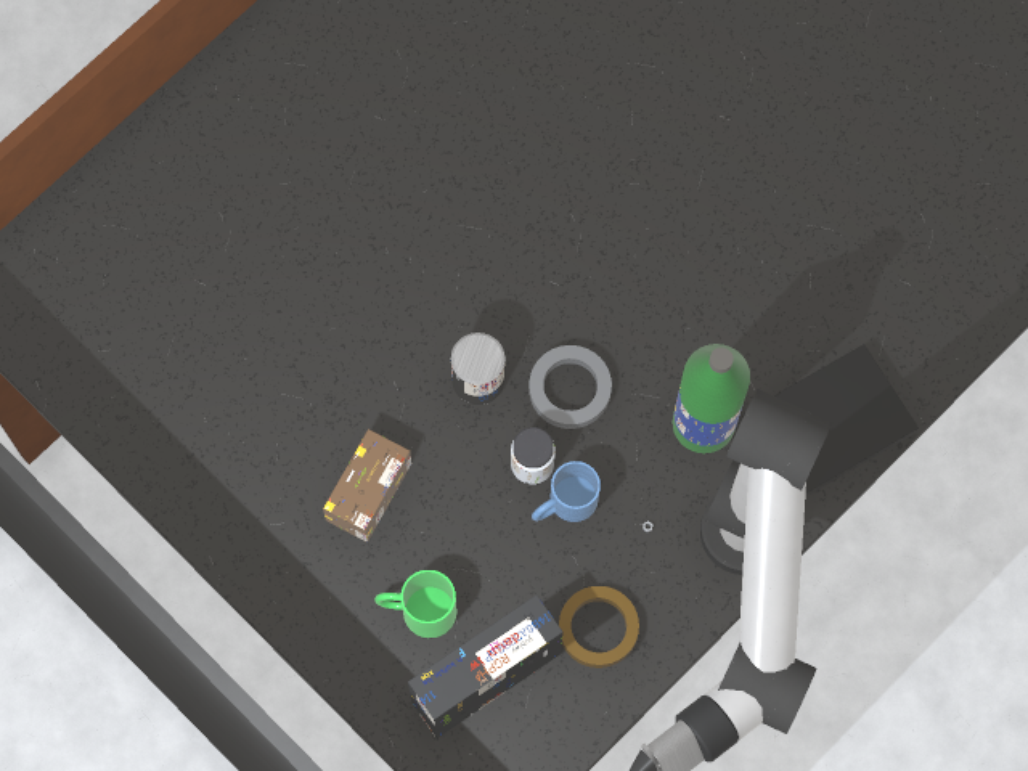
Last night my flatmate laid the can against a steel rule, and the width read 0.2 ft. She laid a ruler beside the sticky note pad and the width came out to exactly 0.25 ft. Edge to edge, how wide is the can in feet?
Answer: 0.2 ft.
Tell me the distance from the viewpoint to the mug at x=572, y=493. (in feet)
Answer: 10.7 ft.
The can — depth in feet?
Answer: 10.5 ft.
